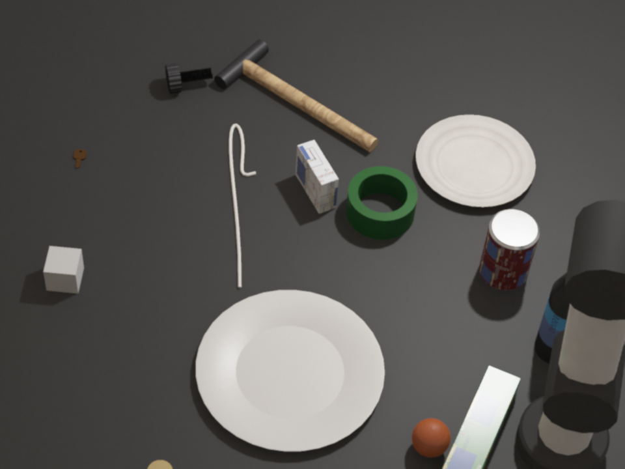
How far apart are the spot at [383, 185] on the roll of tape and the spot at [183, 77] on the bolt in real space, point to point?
0.38 m

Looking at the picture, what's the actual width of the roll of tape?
0.1 m

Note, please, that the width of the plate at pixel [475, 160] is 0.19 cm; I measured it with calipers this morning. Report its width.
It looks closer to 0.19 m, so I'd double-check that 0.19 cm.

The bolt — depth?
2.33 m

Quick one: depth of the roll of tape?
2.22 m

